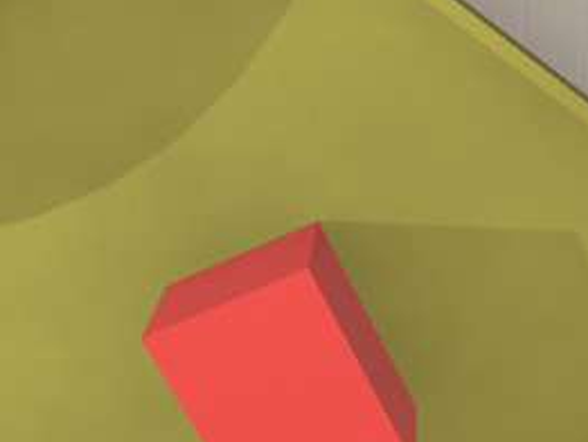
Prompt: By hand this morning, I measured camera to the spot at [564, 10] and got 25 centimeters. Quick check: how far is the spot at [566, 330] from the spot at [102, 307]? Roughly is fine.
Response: Approximately 13 centimeters

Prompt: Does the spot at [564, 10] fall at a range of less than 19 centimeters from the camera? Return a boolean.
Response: False

